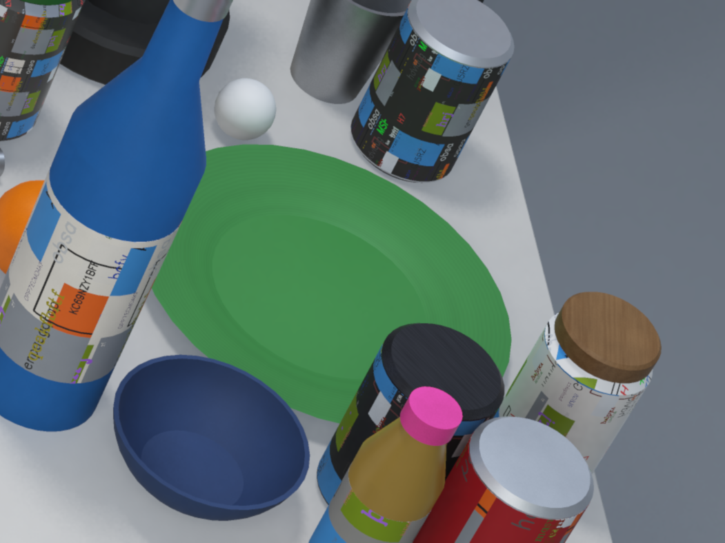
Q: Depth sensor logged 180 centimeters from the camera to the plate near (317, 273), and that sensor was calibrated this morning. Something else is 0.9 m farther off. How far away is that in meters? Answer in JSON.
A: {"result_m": 2.7}
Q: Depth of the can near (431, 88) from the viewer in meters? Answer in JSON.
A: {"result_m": 1.85}
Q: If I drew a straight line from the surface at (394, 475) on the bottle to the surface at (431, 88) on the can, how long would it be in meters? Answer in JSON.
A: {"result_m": 0.4}
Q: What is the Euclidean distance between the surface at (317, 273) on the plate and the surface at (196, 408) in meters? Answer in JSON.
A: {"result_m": 0.17}
